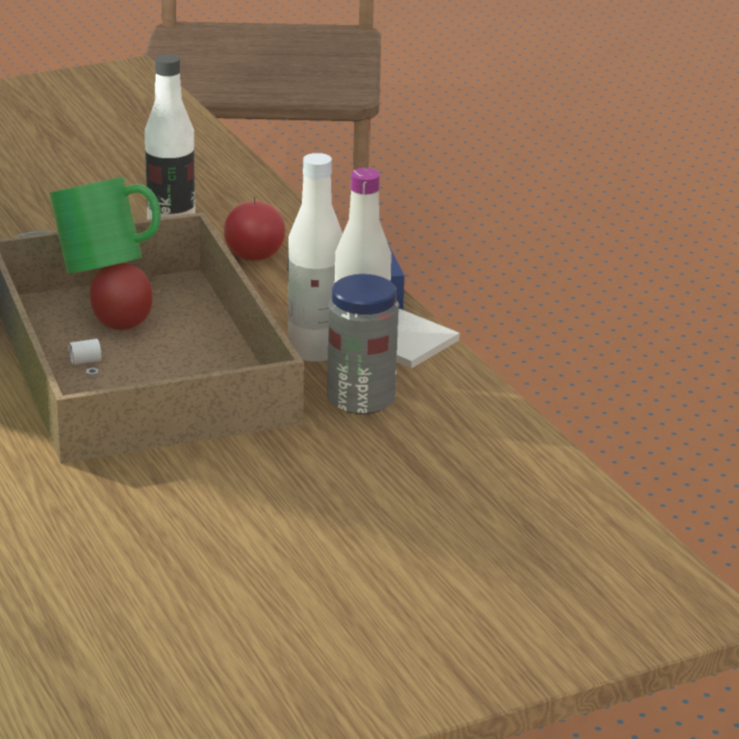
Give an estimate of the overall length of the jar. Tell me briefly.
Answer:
0.15 meters, roughly.
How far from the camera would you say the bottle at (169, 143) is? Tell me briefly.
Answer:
Its depth is about 2.39 meters.
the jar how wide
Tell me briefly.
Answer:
Approximately 0.07 meters.
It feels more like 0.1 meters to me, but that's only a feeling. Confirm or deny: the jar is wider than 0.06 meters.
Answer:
Yes
